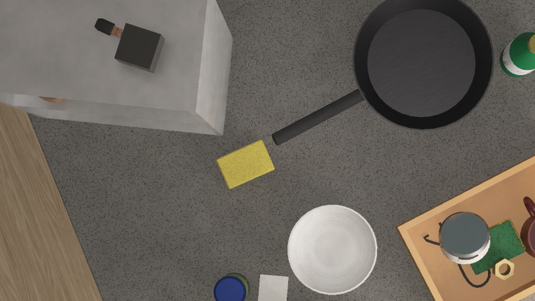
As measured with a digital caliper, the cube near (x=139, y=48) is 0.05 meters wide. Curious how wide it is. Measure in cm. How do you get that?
True span = 5.0 cm (given)
Answer: 5.0 cm
